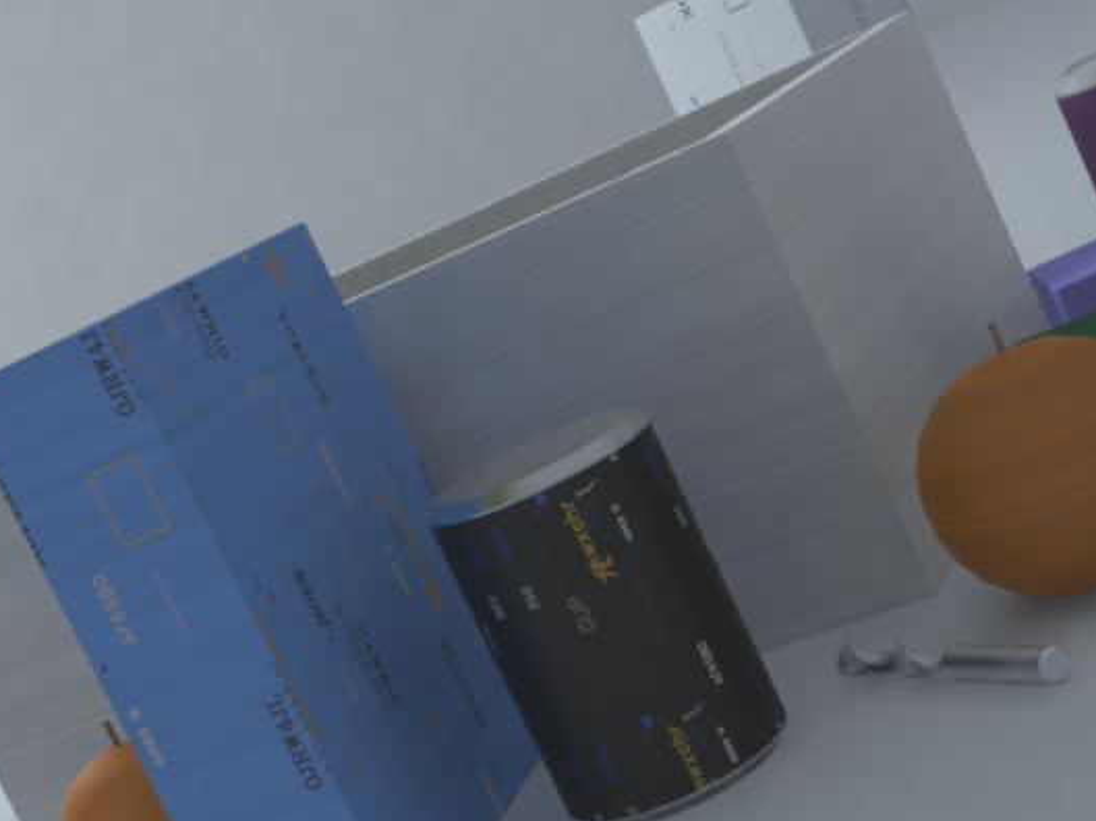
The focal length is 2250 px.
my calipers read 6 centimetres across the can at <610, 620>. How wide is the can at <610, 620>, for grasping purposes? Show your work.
Actual span = 6.0 cm (your figure)
Answer: 6.0 cm
